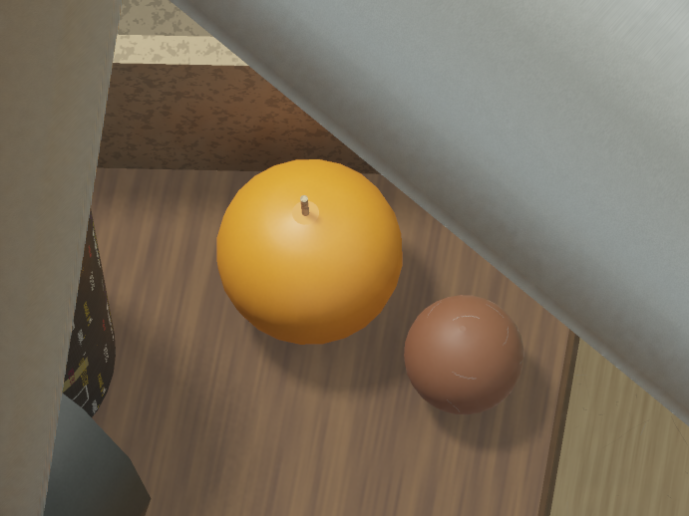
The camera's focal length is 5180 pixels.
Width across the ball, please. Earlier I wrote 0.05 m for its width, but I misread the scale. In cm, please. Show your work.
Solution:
Distance from the camera ≈ 170.7 cm
Edge pixels: (404, 354), (522, 354)
Apparent size = 522 - 404 = 118 px
Actual size = distance from the camera × apparent size / focal length = 170.7 × 118 / 5180 = 3.9 cm
